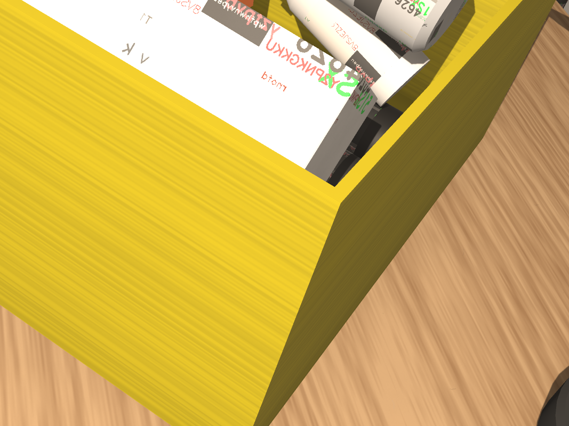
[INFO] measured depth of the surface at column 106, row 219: 39 cm.
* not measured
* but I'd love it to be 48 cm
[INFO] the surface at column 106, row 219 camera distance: 39 cm.
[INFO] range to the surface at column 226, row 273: 36 cm.
